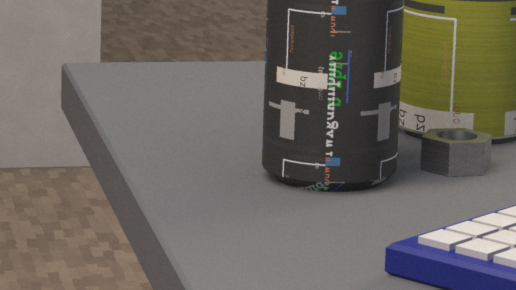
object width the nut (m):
0.034
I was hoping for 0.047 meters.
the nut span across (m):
0.034
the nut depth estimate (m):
1.065
